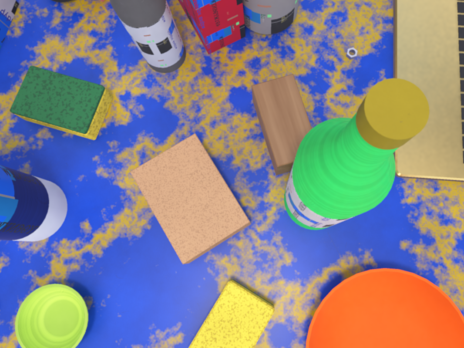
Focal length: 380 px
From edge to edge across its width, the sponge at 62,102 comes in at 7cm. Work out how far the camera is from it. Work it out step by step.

Physical size ≈ 7.0 cm, as given
Endpoints: (54, 128), (69, 76)
Size in pixels = √((69 - 54)² + (128 - 76)²) = 54 px
Distance from the camera = focal length · physical size / size in pixels = 380 · 7.0 / 54 = 49.3 cm
